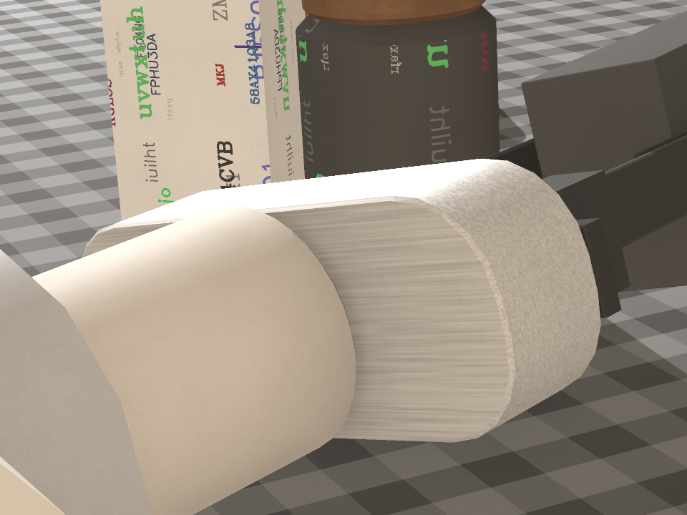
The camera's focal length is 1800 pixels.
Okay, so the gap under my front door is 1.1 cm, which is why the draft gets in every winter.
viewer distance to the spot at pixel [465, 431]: 35.3 cm
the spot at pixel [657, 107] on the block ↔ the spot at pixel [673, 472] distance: 12.7 cm
